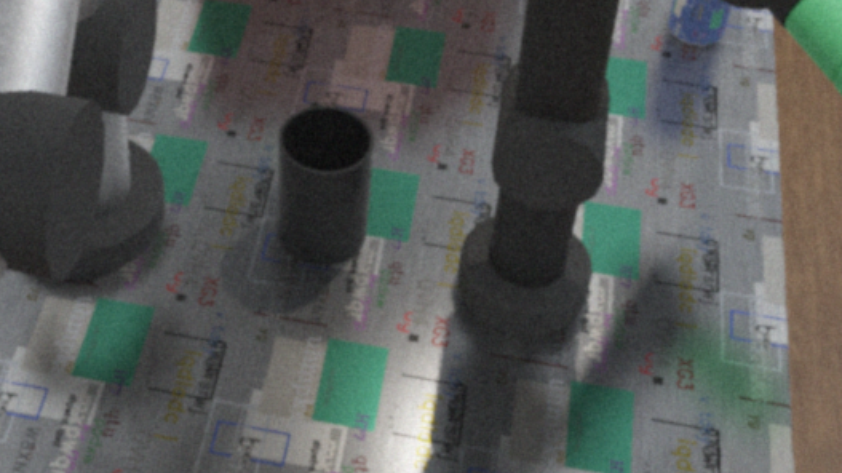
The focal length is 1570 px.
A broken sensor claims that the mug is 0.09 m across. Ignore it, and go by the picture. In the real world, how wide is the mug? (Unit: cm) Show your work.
Distance from the camera ≈ 122.8 cm
Edge pixels: (279, 181), (370, 184)
Size in the image = √((370 - 279)² + (184 - 181)²) = 91 px
Physical size = distance from the camera · size in the image / focal length = 122.8 · 91 / 1570 = 7.1 cm
